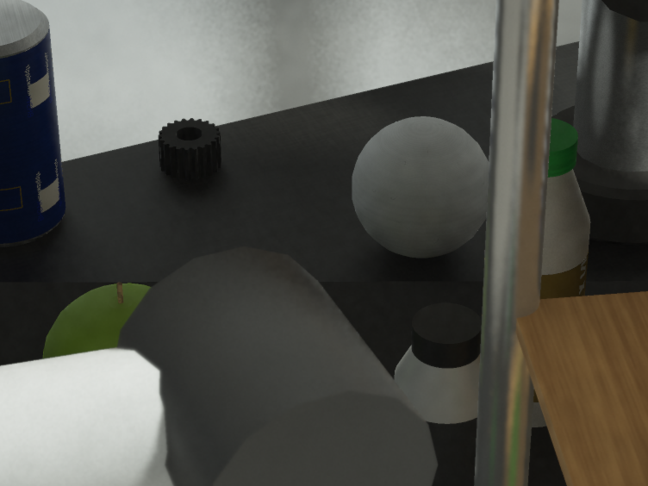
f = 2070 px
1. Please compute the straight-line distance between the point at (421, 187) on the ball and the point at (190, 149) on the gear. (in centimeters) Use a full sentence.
A straight line from the point at (421, 187) on the ball to the point at (190, 149) on the gear would be 16.6 centimetres long.
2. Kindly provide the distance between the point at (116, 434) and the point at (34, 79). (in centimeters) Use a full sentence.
Taking depth into account, the point at (116, 434) and the point at (34, 79) are 64.8 centimetres apart.
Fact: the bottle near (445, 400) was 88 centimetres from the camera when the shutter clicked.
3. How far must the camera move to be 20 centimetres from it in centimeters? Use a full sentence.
It works out to 68 centimetres.
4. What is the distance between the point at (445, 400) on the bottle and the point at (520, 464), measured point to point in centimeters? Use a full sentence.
Between the point at (445, 400) on the bottle and the point at (520, 464), the distance is 13.7 centimetres.
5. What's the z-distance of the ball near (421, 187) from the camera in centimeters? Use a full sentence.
The ball near (421, 187) is at a depth of 105.1 centimetres.
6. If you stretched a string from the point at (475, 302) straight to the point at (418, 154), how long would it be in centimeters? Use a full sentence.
The straight-line distance between the point at (475, 302) and the point at (418, 154) is 8 centimetres.
